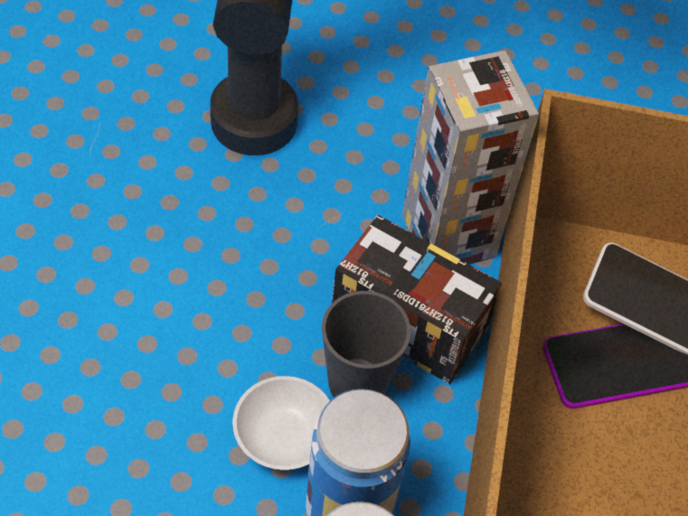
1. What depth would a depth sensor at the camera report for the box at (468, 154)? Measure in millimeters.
1000 mm or so.
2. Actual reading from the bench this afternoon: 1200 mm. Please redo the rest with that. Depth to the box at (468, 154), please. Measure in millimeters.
You said it's 1200 mm.
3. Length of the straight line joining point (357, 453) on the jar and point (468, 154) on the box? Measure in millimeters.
317 mm
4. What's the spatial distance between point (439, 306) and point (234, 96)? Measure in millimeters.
I get 351 mm.
